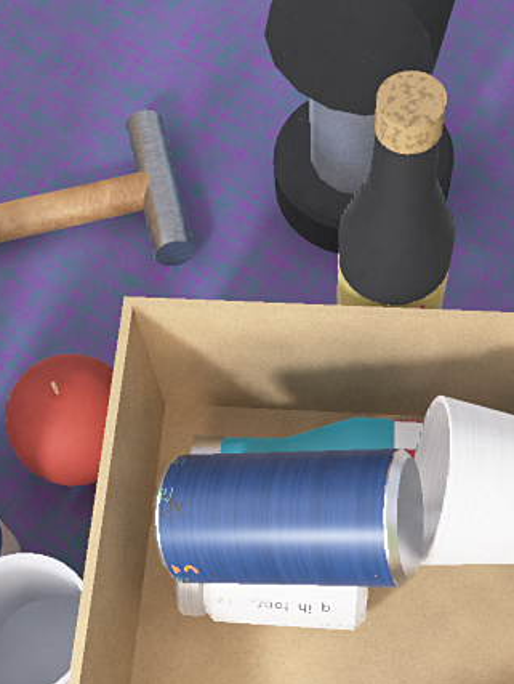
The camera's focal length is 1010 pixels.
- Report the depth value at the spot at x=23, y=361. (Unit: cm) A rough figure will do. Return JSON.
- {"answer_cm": 67}
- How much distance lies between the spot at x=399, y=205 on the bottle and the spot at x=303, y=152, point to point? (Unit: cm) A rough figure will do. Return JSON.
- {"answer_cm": 21}
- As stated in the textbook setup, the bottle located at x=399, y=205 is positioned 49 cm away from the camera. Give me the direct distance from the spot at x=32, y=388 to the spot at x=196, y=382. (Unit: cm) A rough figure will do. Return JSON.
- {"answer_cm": 10}
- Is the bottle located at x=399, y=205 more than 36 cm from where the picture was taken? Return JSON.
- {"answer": true}
